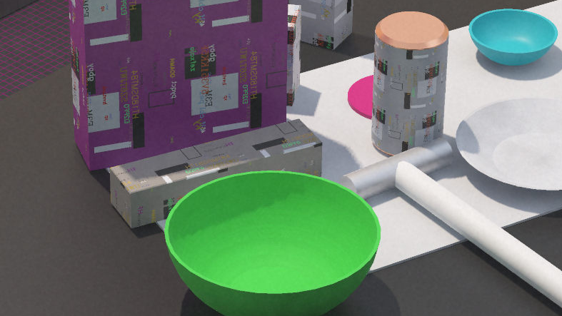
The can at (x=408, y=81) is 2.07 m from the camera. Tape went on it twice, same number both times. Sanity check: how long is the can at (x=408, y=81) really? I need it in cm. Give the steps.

Distance from the camera = 207.0 cm (given)
Opposite edges: (407, 150), (412, 11)
Apparent size = sqrt((412 - 407)^2 + (150 - 11)^2) = 139 px
Focal length ≈ 2280 px
Physical size = distance from the camera * apparent size / focal length = 207.0 * 139 / 2280 = 12.6 cm
